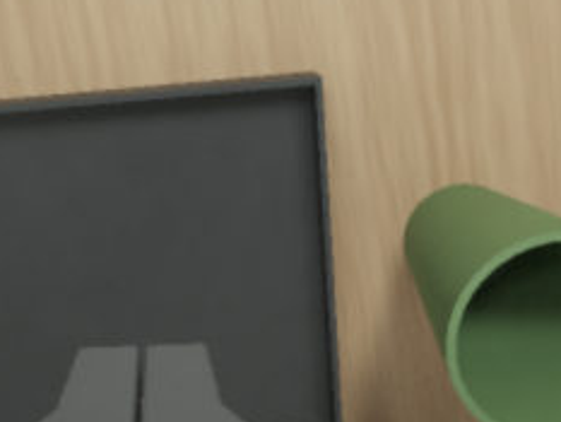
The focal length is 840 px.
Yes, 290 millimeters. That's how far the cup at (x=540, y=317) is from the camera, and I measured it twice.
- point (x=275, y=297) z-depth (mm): 319
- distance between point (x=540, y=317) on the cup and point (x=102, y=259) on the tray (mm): 153
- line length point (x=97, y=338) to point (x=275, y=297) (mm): 69
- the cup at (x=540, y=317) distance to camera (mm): 290
